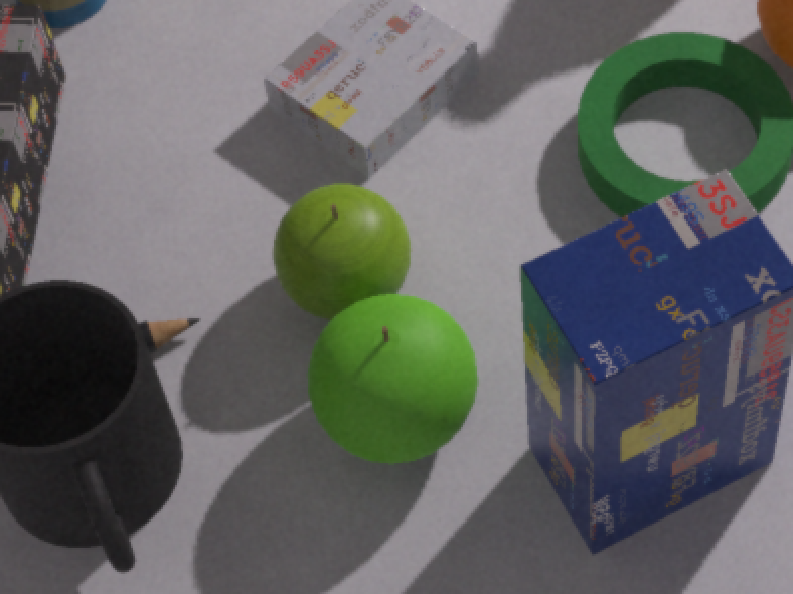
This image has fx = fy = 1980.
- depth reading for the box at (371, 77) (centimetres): 101
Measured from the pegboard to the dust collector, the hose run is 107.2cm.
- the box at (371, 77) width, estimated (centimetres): 9.1
